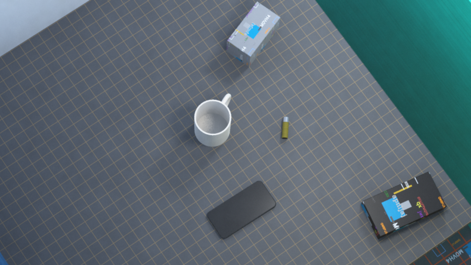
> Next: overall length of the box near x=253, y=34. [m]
roughly 0.14 metres
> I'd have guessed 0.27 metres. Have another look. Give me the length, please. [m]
roughly 0.14 metres
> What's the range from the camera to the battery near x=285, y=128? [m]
roughly 2.66 metres
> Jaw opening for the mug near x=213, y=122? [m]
roughly 0.08 metres
